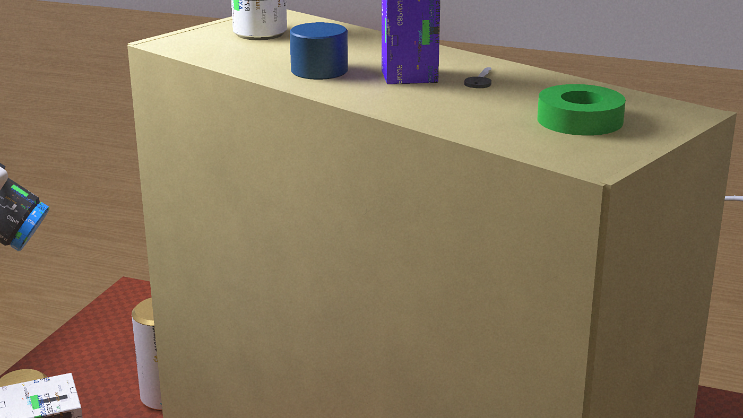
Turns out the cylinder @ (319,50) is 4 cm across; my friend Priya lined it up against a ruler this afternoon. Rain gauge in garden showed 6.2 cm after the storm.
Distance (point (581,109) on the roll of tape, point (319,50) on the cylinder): 19.7 cm.
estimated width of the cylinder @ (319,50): 4 cm.
